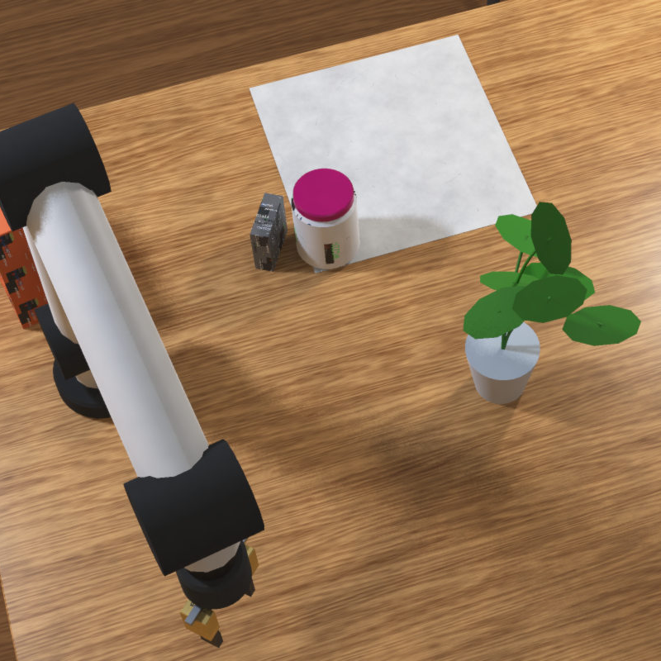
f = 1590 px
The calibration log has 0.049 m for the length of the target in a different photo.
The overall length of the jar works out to 0.14 m.
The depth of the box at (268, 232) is 2.12 m.
